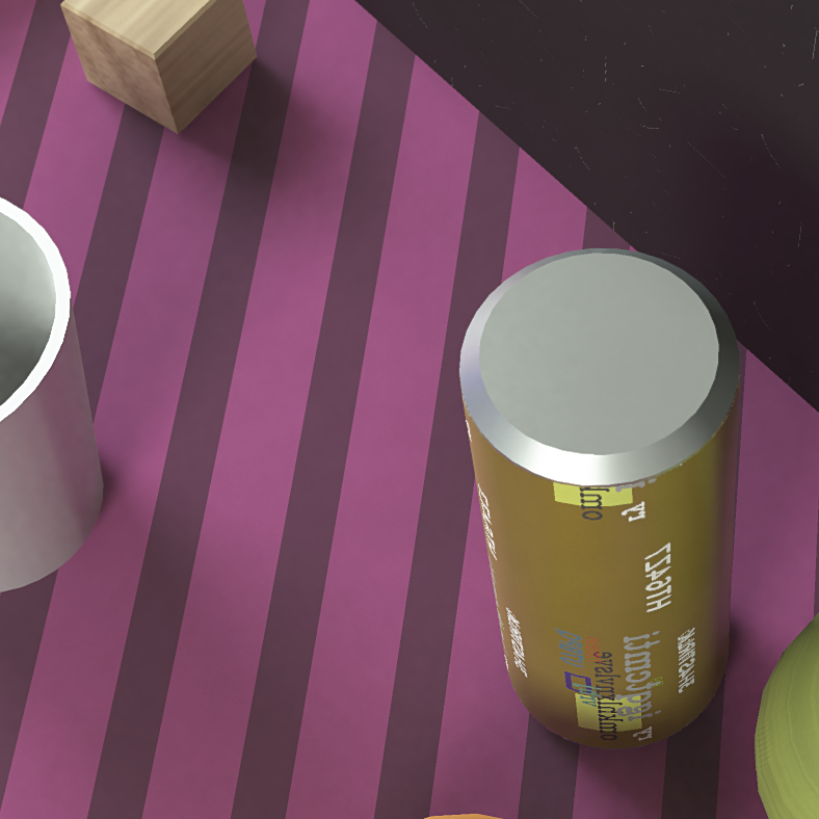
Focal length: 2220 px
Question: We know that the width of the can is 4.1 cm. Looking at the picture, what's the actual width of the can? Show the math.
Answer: Real span = 4.1 cm (from the question)
Answer: 4.1 cm
